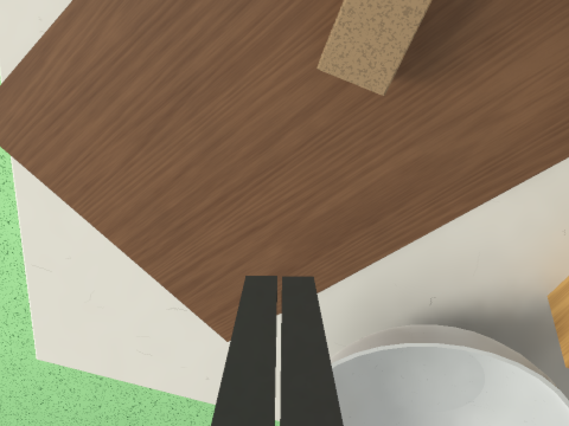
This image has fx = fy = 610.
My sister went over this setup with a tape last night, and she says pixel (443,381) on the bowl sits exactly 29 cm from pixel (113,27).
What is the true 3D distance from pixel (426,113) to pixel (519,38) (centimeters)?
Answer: Roughly 5.2 cm
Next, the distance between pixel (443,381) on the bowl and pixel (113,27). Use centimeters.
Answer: 29 cm
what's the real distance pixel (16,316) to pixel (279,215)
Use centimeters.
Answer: Roughly 141.4 cm
